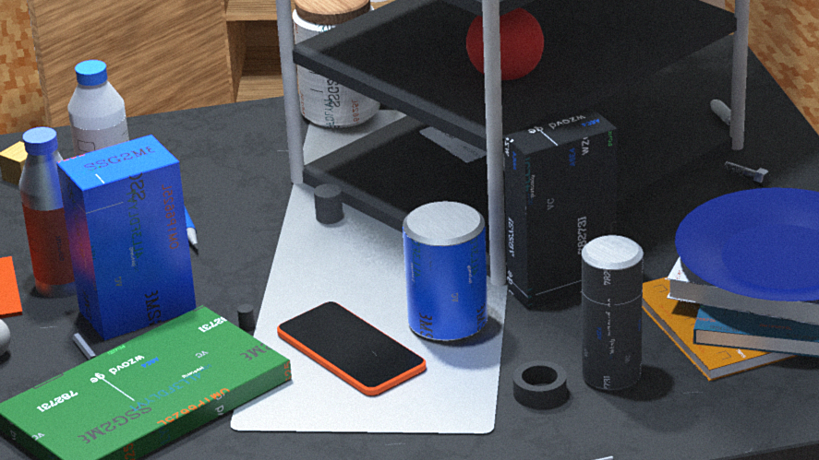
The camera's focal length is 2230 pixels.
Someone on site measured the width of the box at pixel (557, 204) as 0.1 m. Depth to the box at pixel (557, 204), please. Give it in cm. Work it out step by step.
Real size = 10.0 cm (your figure)
Opposite edges: (506, 211), (616, 208)
Size in pixels = √((616 - 506)² + (211 - 208)²) = 110 px
Depth = focal length · real size / size in pixels = 2230 · 10.0 / 110 = 202.7 cm
